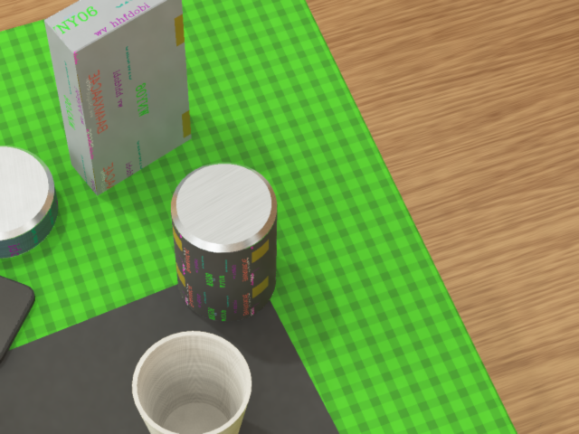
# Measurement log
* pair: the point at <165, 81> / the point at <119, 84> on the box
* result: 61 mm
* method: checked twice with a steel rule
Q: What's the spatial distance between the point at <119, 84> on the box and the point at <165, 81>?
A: 61 mm
